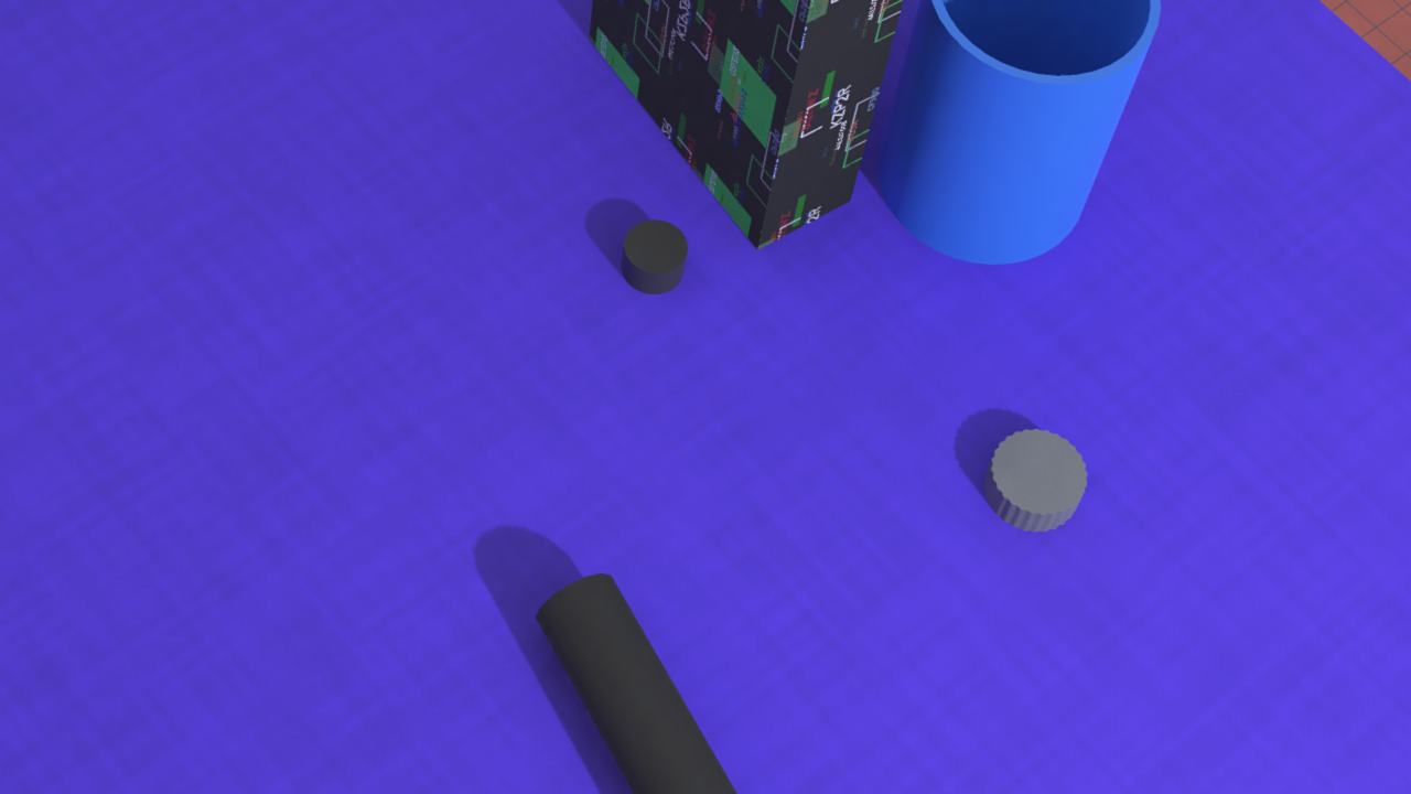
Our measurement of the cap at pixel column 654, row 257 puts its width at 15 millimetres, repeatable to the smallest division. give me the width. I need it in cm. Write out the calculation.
True size ≈ 1.5 cm (as stated)
Answer: 1.5 cm
